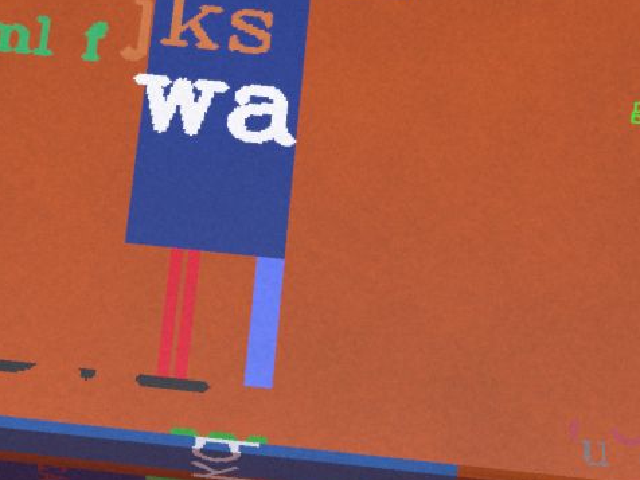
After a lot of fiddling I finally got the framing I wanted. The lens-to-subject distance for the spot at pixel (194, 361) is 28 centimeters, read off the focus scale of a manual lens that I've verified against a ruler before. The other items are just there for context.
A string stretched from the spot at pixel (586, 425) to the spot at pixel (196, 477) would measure 4 centimeters.
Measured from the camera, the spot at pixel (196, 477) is 28 centimeters away.
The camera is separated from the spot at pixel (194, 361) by 28 centimeters.
